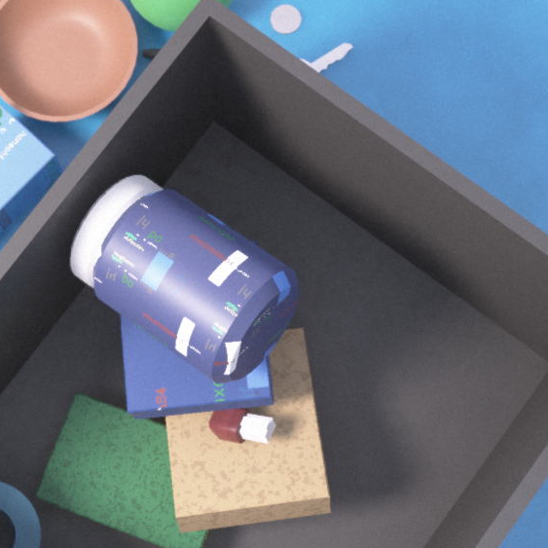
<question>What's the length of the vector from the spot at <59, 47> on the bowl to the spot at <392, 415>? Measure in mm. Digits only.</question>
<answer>294</answer>
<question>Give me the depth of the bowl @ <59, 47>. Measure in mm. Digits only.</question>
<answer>827</answer>
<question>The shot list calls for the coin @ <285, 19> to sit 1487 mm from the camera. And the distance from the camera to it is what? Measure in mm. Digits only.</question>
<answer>837</answer>
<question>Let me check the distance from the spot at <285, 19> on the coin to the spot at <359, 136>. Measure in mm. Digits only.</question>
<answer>192</answer>
